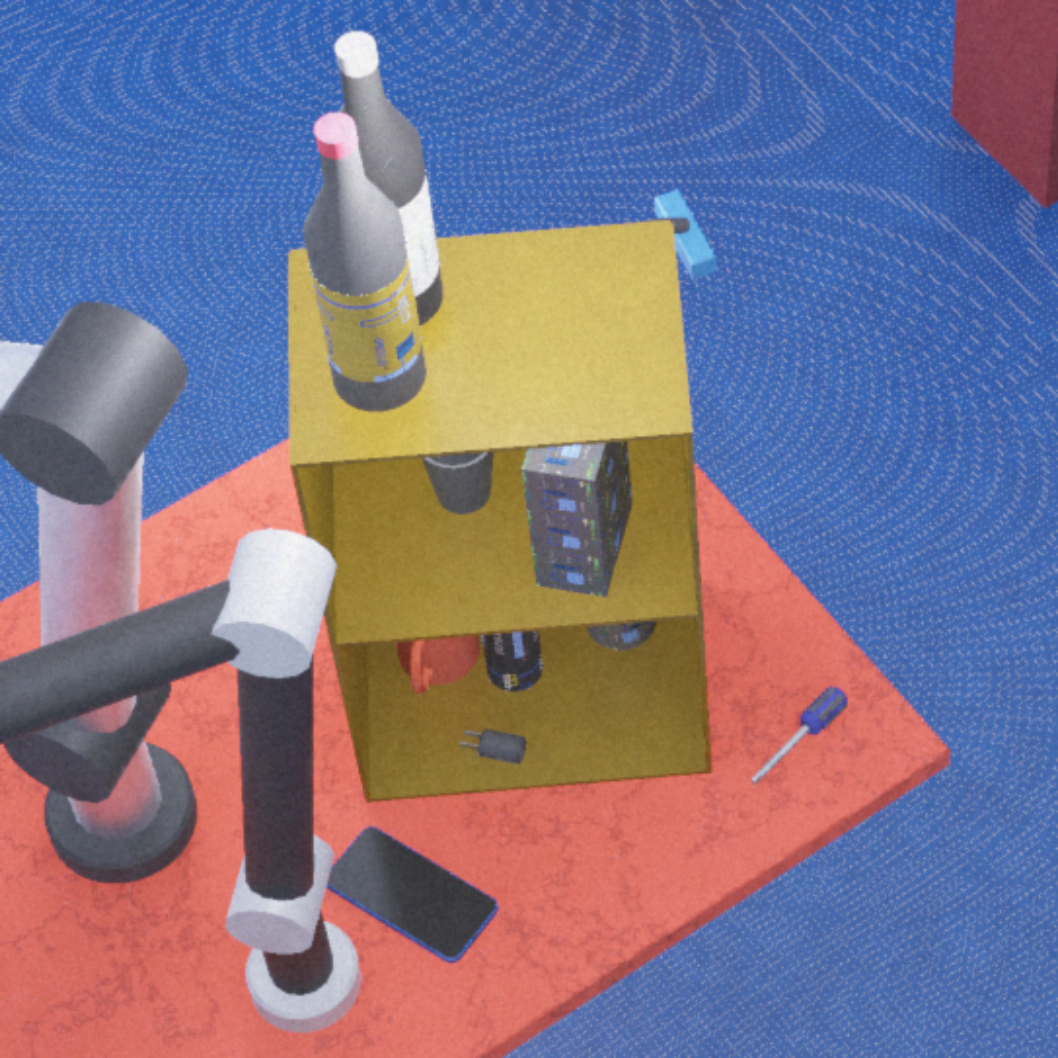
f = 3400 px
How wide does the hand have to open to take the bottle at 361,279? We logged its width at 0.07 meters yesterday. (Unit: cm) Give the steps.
Actual span ≈ 7.0 cm (from the question)
Answer: 7.0 cm
